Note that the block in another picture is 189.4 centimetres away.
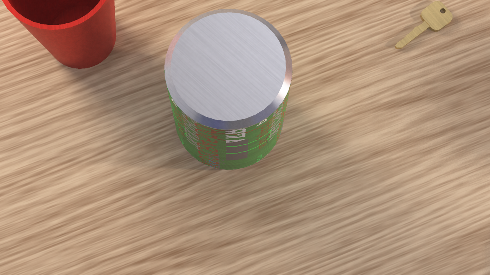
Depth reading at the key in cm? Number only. 65
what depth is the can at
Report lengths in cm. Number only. 52.3
